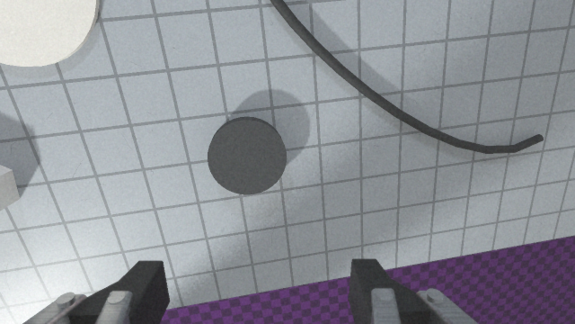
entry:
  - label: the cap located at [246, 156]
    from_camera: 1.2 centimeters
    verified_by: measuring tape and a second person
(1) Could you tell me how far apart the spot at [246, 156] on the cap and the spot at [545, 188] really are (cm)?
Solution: About 27.9 centimeters
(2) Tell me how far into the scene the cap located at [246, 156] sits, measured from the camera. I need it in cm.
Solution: 1.2 centimeters can't be right. It looks like about 21.1 centimeters.
